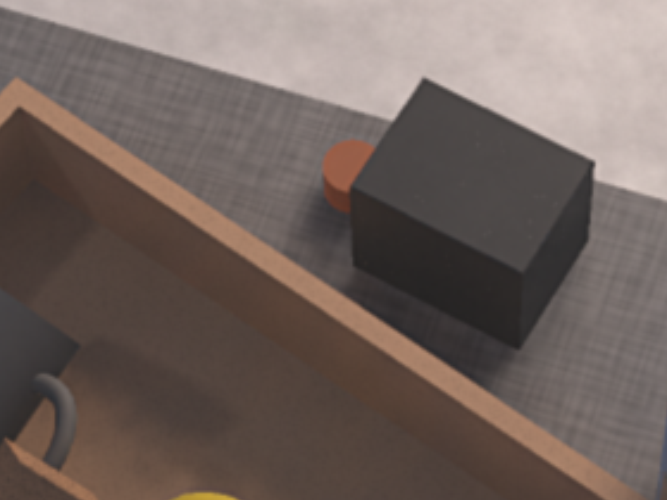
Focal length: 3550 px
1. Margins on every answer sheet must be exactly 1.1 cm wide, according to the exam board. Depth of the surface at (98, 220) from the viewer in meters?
1.75 m.
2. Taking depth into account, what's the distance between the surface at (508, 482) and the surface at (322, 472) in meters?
0.09 m.
